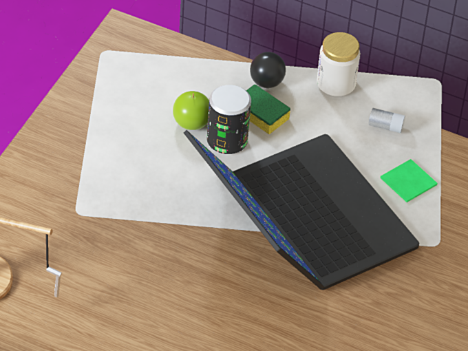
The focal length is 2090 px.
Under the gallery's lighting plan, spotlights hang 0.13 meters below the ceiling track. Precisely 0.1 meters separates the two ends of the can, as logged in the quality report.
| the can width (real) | 0.06 meters |
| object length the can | 0.1 meters |
